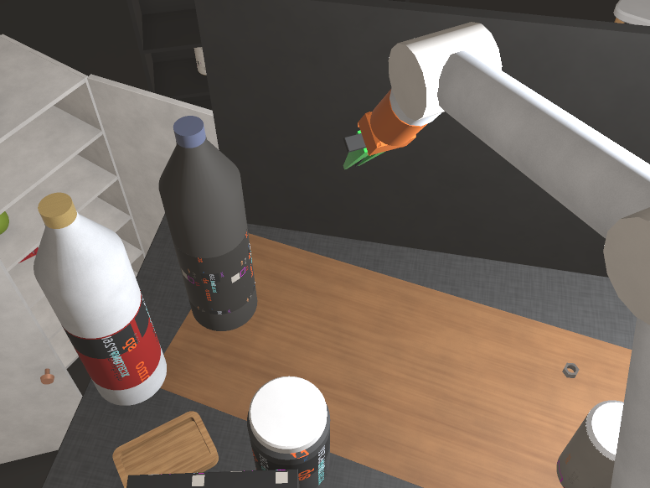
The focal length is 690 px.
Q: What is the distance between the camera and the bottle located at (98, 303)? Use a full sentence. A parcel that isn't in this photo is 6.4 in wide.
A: The z-distance from the camera to the bottle located at (98, 303) is 26.2 in.
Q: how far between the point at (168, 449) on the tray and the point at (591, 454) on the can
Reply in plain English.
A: Straight-line distance, the point at (168, 449) on the tray to the point at (591, 454) on the can: 17.9 in.
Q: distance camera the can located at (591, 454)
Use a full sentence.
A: The camera is separated from the can located at (591, 454) by 27 in.
